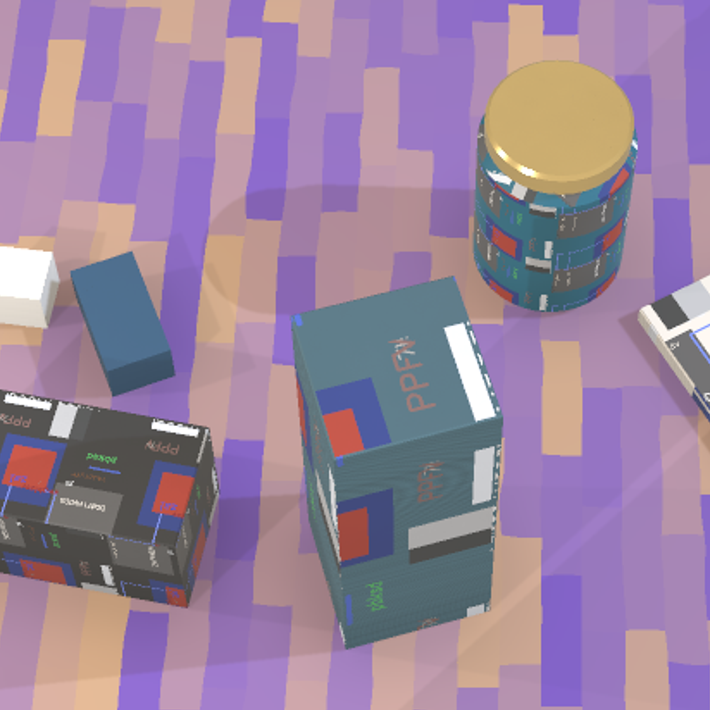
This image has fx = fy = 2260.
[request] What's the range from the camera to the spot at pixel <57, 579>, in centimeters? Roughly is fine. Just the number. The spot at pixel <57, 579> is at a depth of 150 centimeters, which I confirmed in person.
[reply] 150
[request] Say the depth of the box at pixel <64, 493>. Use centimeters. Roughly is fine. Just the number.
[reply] 143
